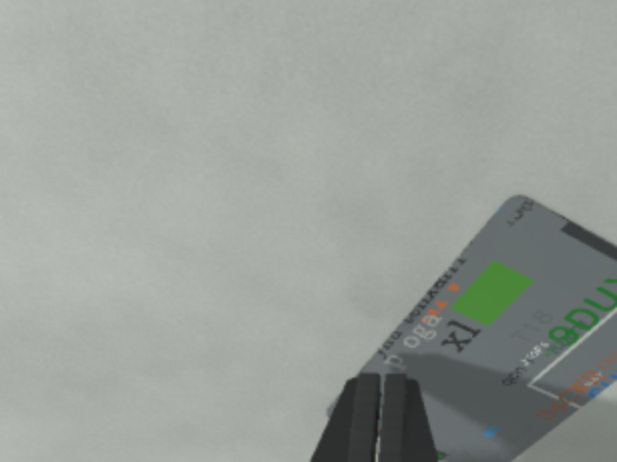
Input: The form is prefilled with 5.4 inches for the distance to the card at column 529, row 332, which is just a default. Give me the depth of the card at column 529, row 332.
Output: About 5.3 inches.
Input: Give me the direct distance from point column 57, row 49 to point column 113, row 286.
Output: About 2.2 inches.
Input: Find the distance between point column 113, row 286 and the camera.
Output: About 5.9 inches.
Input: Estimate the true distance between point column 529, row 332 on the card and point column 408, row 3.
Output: About 3.1 inches.
